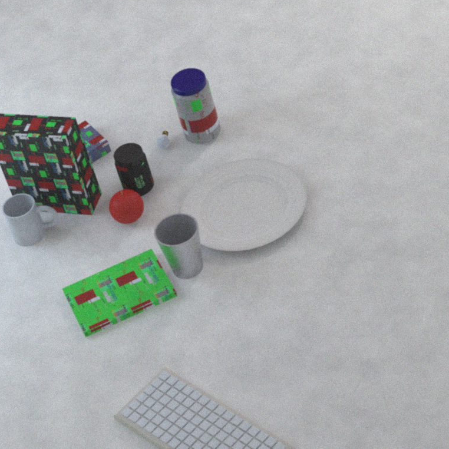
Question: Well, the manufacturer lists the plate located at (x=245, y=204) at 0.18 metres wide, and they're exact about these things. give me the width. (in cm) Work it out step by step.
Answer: Real size ≈ 18.0 cm (as stated)
There's nothing to calculate: the width is 18.0 cm.
